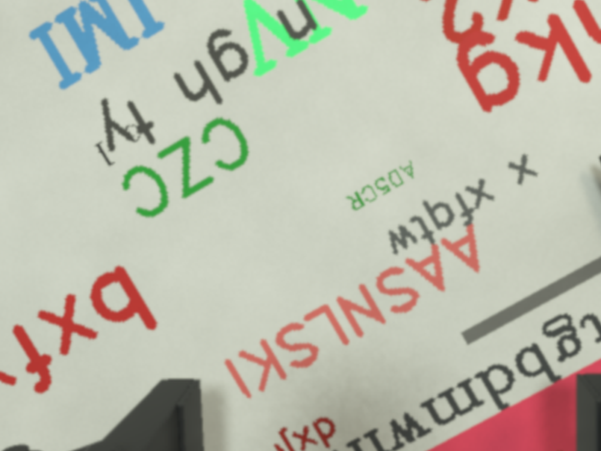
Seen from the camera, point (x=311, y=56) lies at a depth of 17.8 centimeters.
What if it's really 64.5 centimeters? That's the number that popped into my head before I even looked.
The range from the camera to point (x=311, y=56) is 17.8 centimeters.
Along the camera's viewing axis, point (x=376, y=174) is 18 centimeters out.
